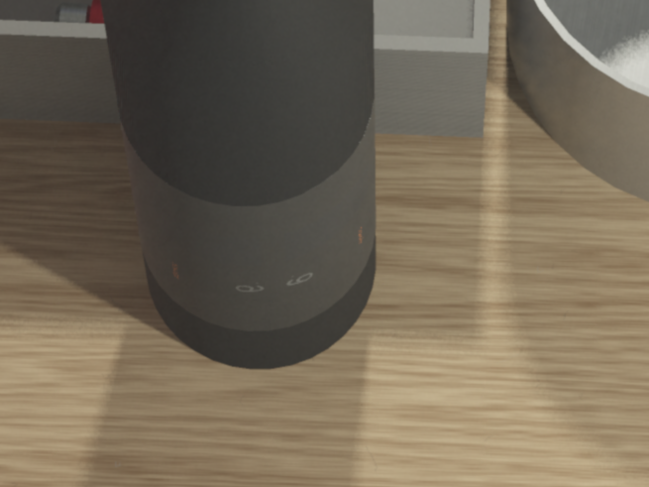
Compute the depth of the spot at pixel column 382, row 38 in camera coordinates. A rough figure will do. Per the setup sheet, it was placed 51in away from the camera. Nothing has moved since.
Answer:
51in
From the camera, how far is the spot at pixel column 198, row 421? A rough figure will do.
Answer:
52in
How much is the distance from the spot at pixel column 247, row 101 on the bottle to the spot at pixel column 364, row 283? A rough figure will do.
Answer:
8in
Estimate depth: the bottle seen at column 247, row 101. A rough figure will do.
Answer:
44in
